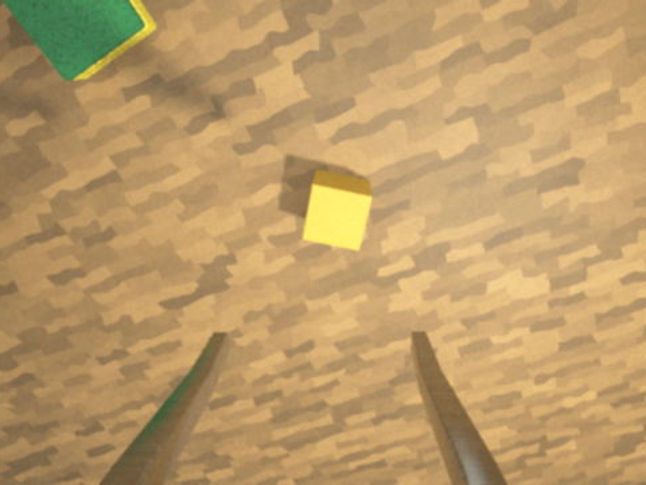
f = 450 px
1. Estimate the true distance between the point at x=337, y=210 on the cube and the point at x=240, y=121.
Approximately 4 inches
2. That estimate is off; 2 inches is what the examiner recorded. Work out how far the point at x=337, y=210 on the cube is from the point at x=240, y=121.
2 inches
